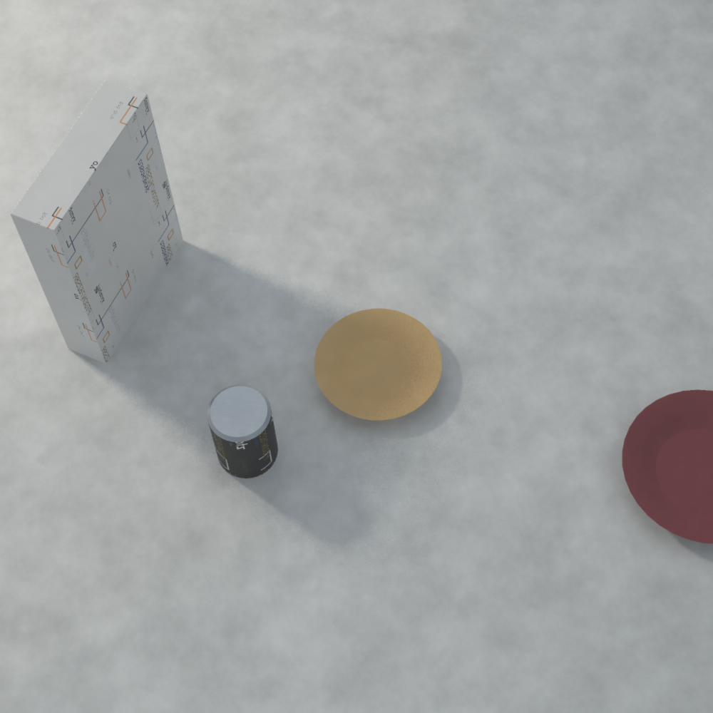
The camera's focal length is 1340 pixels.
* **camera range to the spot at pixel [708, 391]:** 5.4 ft
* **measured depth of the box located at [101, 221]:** 5.1 ft
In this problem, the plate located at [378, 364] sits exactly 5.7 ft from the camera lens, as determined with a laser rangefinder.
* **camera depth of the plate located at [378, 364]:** 5.7 ft
